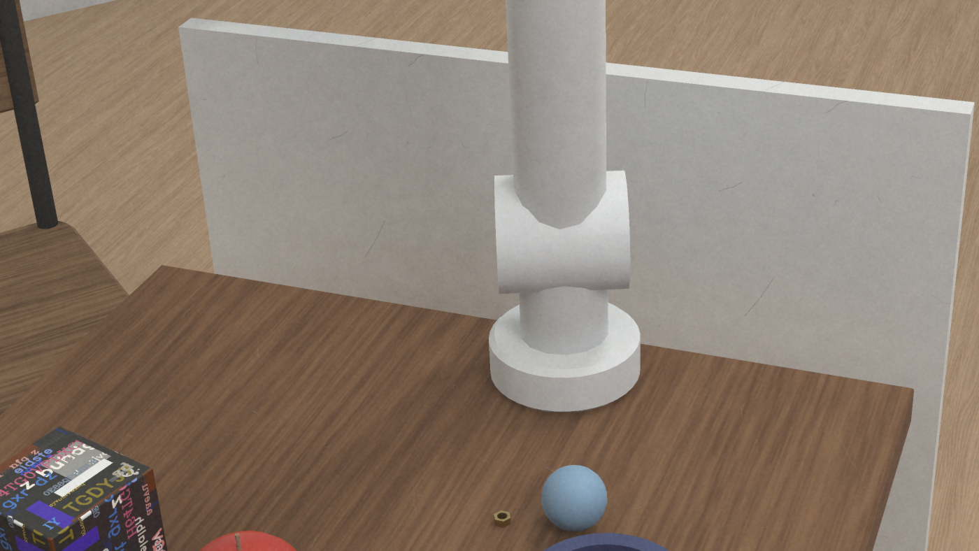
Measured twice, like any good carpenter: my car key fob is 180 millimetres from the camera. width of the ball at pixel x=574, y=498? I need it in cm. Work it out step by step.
Depth ≈ 101.9 cm
Edge pixels: (541, 498), (606, 498)
Size in pixels = 606 − 541 = 65 px
Focal length ≈ 1710 px
True size = depth × size in pixels ÷ focal length = 101.9 × 65 ÷ 1710 = 3.9 cm
